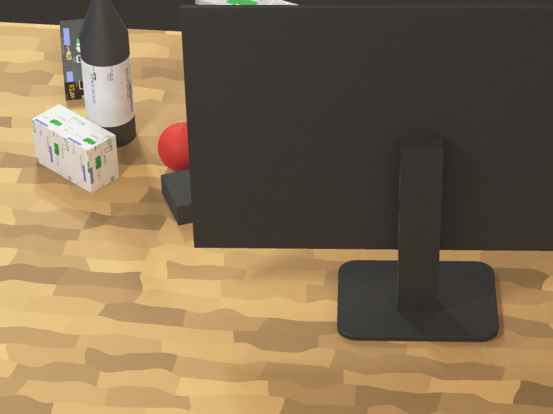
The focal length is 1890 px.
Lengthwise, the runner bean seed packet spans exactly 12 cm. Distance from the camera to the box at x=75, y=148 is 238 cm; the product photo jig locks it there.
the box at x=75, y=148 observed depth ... 238 cm
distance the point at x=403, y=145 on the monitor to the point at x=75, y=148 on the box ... 51 cm
